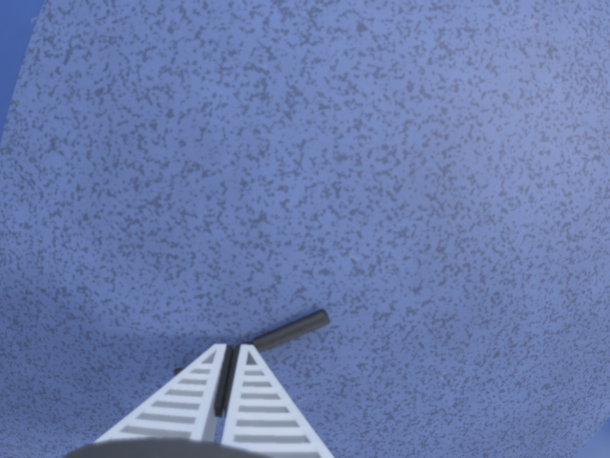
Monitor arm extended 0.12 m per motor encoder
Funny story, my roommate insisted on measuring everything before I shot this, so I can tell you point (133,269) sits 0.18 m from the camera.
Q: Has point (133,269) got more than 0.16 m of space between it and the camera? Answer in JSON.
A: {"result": true}
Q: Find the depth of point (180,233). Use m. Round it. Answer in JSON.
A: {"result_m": 0.18}
